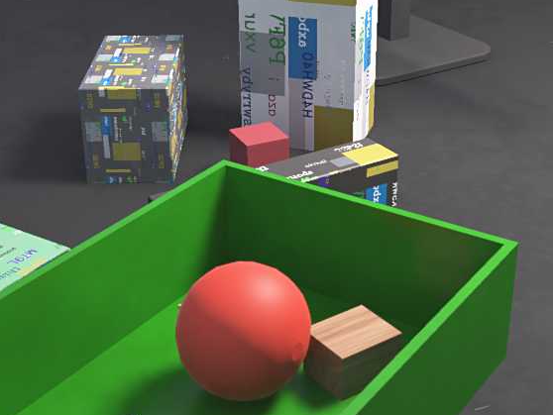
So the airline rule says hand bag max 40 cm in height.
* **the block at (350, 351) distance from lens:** 55.3 cm.
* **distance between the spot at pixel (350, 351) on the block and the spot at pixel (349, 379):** 1.6 cm.
